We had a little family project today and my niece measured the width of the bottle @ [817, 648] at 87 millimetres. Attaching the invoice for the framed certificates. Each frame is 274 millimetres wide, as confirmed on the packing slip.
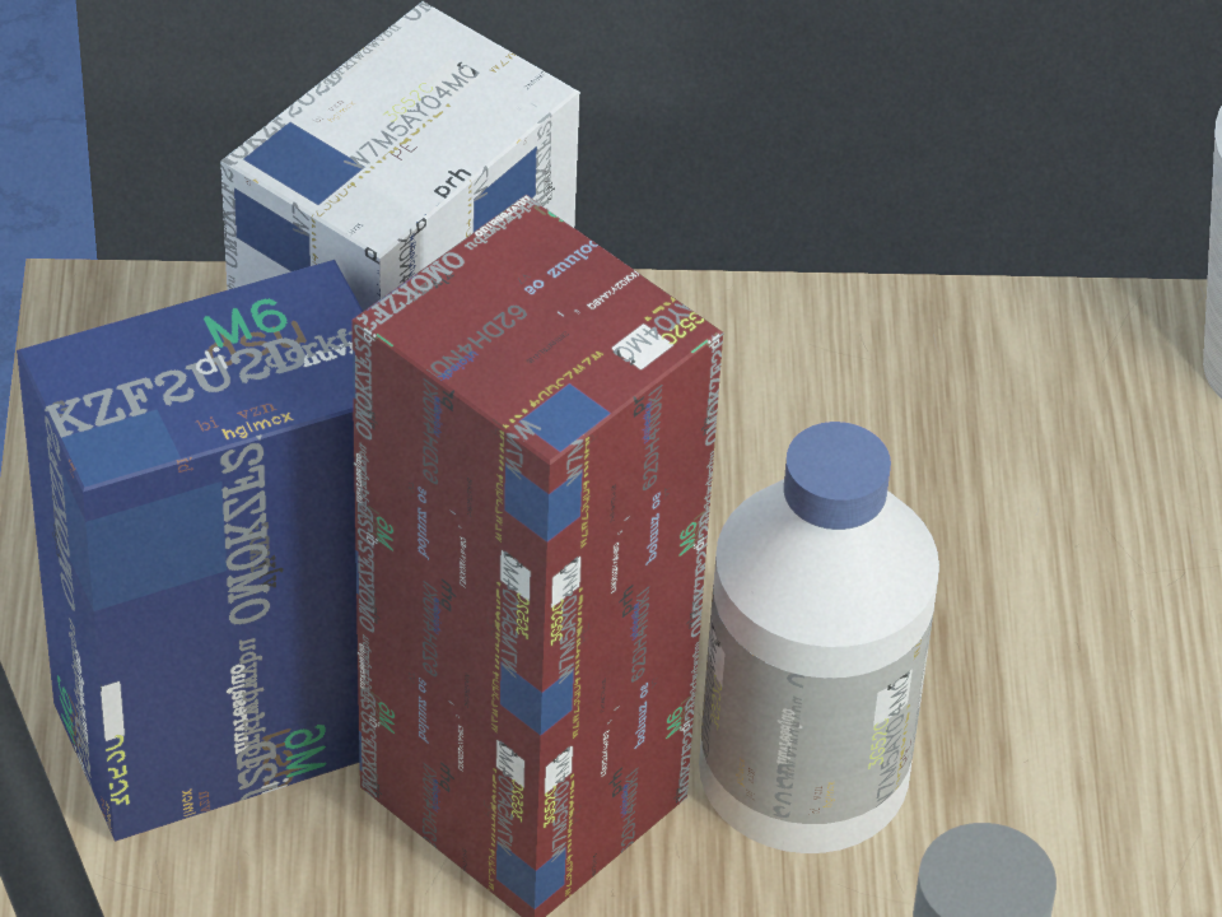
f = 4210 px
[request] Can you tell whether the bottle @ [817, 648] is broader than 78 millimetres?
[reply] yes
